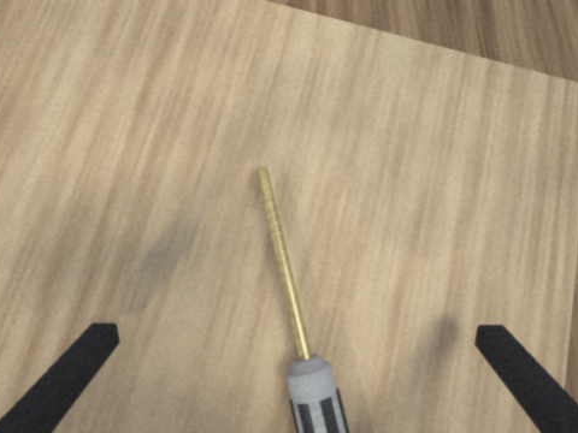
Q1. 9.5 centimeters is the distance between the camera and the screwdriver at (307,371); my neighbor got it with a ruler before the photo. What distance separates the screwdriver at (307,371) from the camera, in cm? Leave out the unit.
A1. 9.5

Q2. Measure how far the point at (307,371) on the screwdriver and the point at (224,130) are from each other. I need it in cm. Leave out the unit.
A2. 7.9

